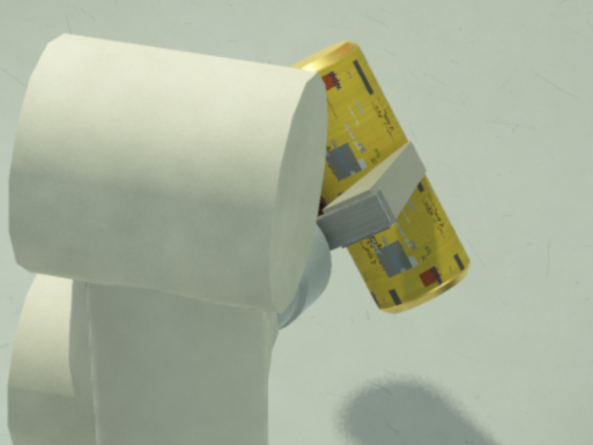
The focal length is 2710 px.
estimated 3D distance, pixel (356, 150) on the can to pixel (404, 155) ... 27 millimeters
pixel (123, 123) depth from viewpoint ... 920 millimeters
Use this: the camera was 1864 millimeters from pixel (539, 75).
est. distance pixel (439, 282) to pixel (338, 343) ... 209 millimeters
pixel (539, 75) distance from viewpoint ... 1864 millimeters
